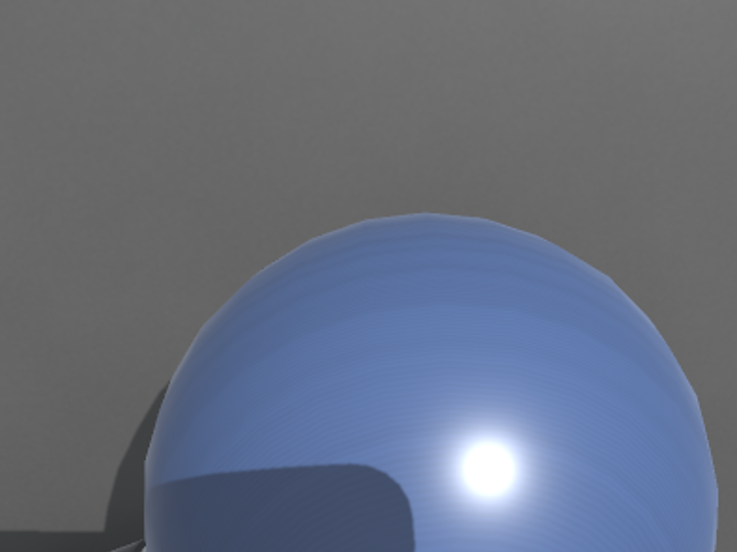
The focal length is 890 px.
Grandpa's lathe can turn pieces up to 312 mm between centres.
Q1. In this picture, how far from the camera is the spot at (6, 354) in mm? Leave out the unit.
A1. 117

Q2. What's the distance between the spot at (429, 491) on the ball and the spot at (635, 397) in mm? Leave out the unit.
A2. 20

